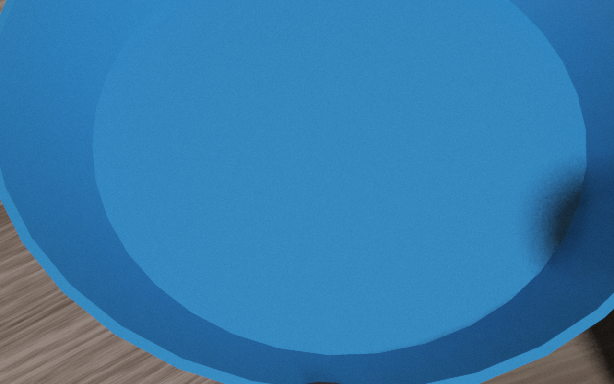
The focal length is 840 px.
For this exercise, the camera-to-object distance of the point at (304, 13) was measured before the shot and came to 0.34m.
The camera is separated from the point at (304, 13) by 0.34m.
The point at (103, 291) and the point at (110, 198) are 0.06m apart.
